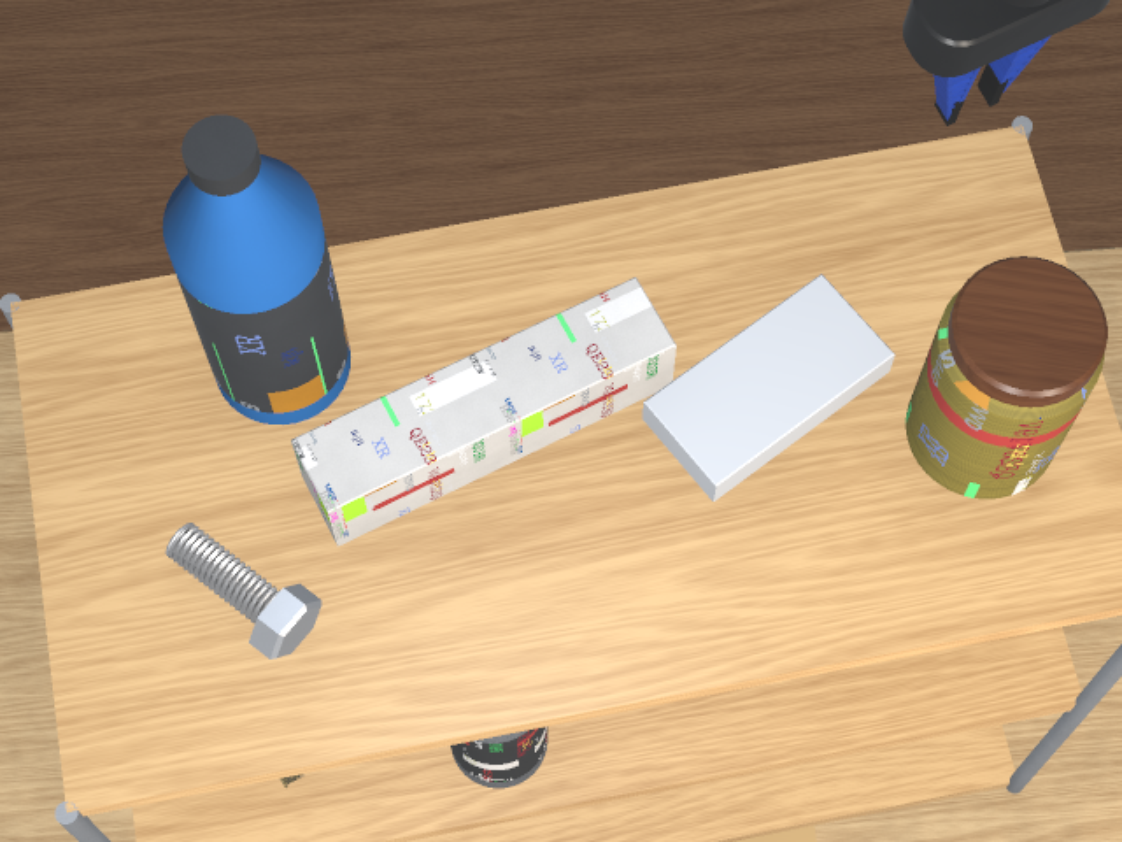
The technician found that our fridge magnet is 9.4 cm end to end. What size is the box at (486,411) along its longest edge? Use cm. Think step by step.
Depth ≈ 98.9 cm
Edges: (312, 494), (666, 326)
Span in pixels = sqrt((666 - 312)^2 + (494 - 326)^2) = 392 px
Focal length ≈ 2150 px
True span = depth * span in pixels / focal length = 98.9 * 392 / 2150 = 18.0 cm
